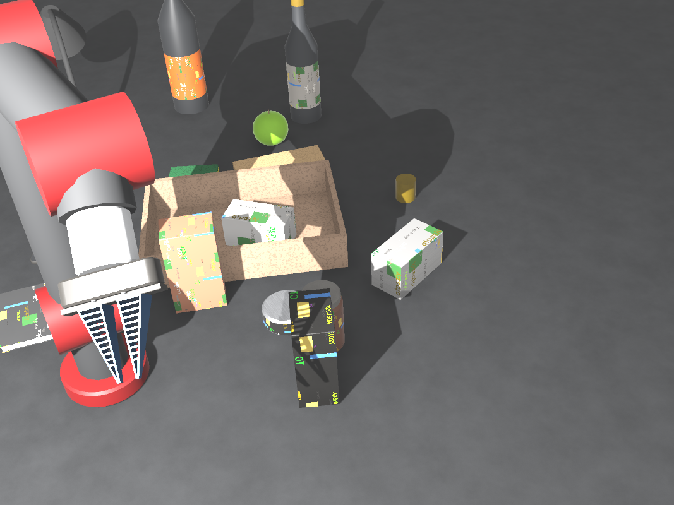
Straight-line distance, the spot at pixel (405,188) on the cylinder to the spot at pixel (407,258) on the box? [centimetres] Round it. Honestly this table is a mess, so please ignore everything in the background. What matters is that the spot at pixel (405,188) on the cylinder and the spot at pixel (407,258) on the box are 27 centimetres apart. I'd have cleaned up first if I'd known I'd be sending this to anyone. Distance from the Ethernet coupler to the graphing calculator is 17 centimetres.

27 centimetres

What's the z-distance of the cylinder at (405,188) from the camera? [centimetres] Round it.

156 centimetres

